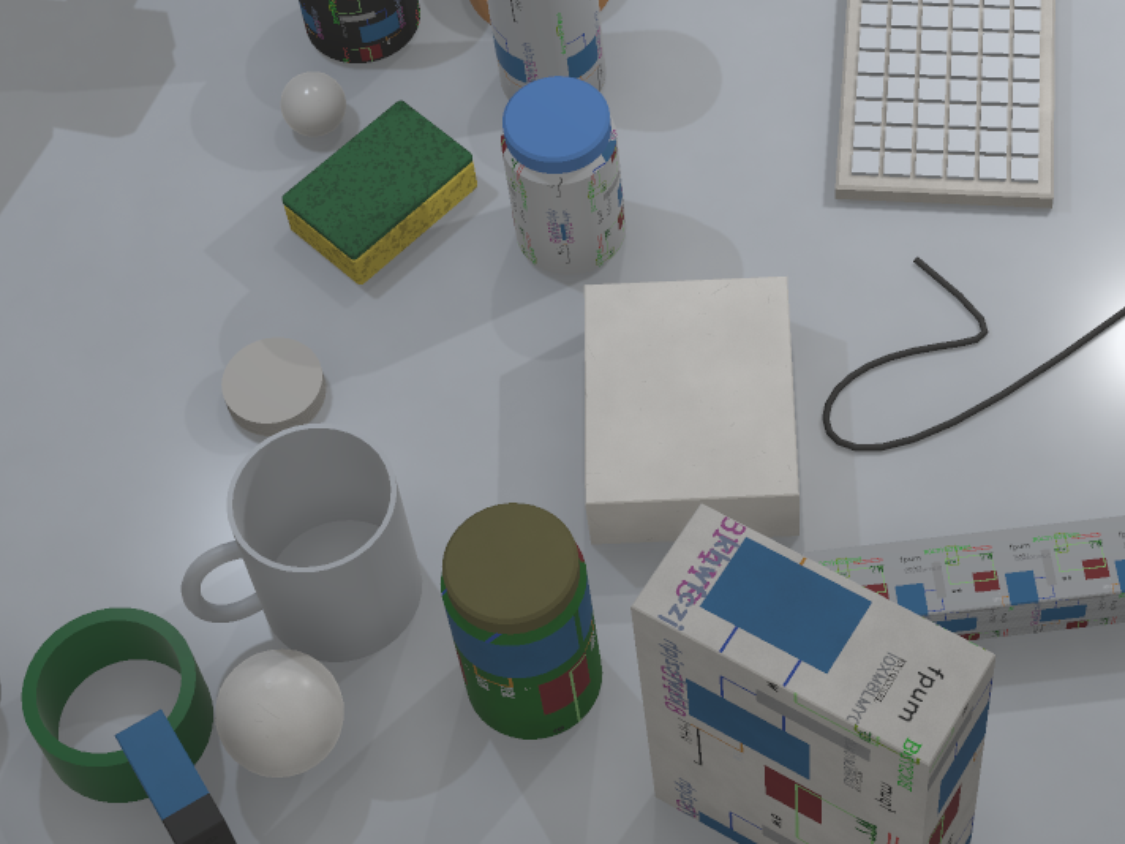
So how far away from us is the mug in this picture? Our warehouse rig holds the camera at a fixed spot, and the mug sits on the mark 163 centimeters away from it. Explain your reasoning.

Distance ≈ 163.0 cm (as stated)
No estimate is needed, so the answer is 163.0 cm.
